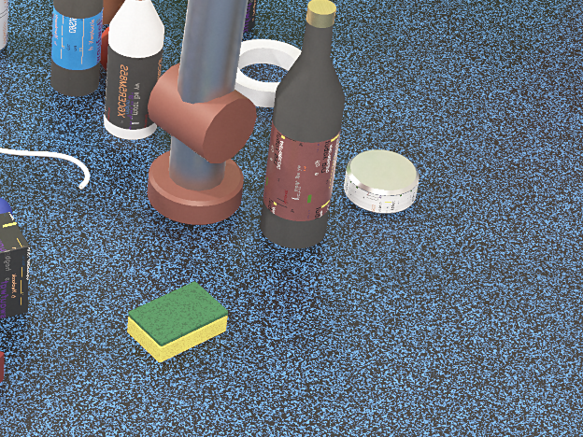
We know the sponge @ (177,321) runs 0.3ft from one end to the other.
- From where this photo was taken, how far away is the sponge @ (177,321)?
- 6.5ft
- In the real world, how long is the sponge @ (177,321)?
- 0.3ft
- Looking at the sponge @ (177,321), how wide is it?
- 0.2ft
